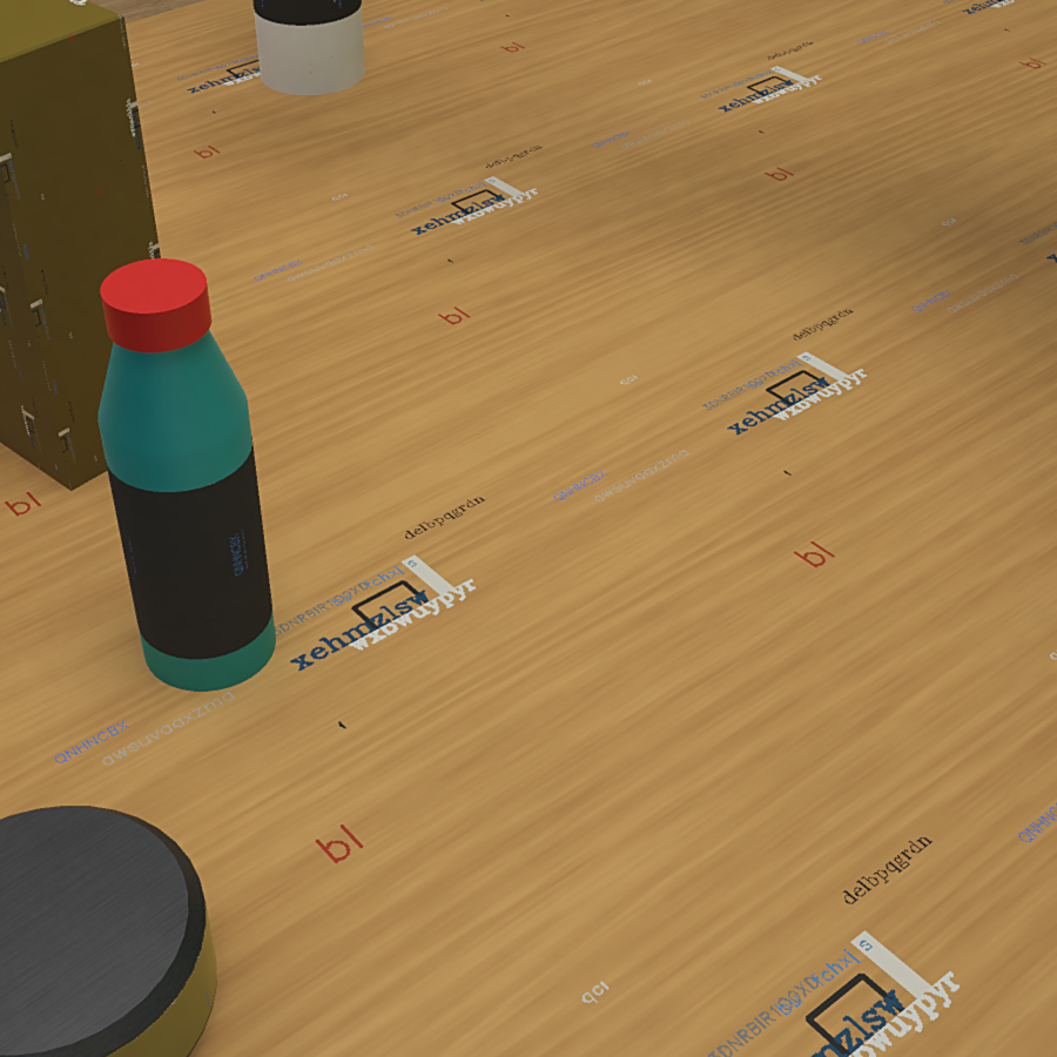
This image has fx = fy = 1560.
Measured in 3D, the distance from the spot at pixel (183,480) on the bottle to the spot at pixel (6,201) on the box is 13.2 cm.
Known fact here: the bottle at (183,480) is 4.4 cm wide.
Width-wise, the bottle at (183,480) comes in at 4.4 cm.
